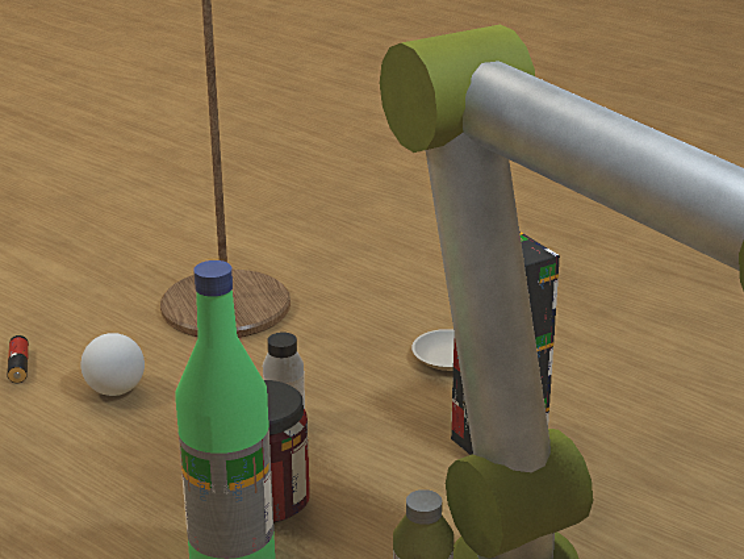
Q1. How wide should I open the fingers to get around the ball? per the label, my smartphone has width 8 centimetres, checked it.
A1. Around 6.6 centimetres, I'd say.

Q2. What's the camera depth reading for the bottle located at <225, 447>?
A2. Around 114.5 centimetres.

